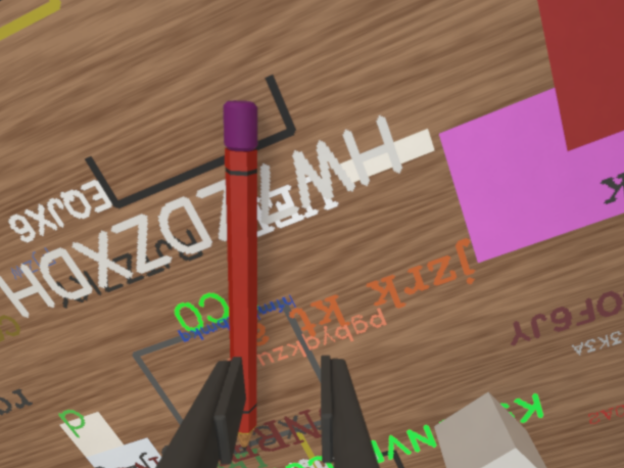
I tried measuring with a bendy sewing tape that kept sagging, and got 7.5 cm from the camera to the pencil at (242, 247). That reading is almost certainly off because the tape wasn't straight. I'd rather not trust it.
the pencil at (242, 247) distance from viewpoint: 11.3 cm
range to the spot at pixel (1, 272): 12.6 cm
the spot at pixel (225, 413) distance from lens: 7.7 cm
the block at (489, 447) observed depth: 12.3 cm
